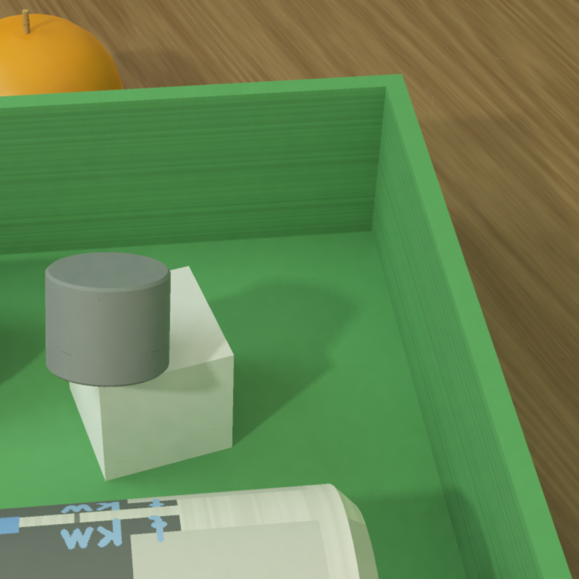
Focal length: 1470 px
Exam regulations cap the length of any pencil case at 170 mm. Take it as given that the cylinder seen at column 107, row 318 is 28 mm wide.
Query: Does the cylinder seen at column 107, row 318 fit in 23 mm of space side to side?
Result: no
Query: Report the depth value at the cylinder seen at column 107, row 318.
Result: ~325 mm
